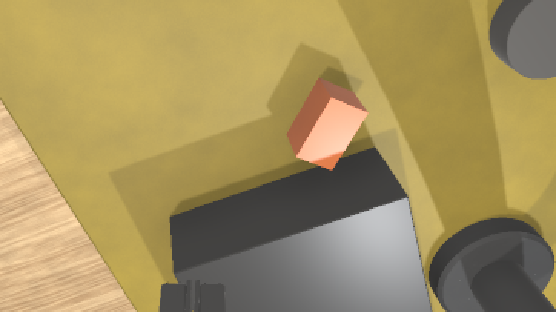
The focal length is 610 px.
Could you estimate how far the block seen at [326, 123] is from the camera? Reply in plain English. I'd estimate 0.374 meters.
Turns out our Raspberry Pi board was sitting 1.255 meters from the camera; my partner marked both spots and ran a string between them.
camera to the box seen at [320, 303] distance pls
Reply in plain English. Approximately 0.405 meters.
